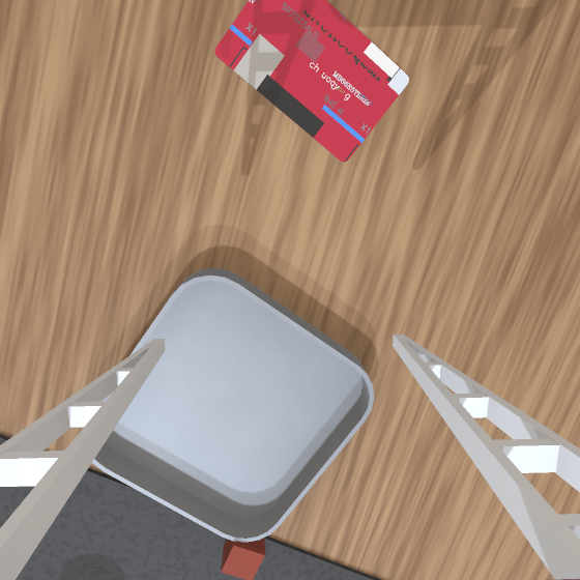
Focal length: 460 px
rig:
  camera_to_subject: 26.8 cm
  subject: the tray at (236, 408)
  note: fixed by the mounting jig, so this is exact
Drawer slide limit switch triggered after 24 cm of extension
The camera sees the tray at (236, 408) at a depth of 26.8 cm.
